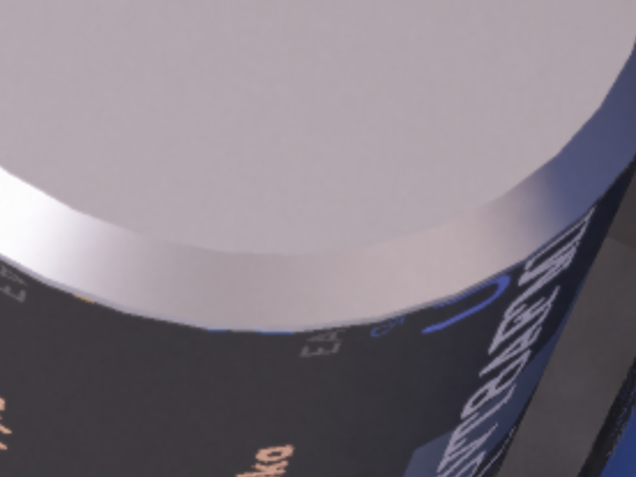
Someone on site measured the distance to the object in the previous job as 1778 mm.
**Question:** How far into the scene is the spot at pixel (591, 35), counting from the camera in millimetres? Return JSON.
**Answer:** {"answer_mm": 415}

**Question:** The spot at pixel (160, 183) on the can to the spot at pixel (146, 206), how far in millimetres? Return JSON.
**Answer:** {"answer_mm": 2}

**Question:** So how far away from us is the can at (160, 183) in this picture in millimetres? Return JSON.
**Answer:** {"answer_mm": 402}

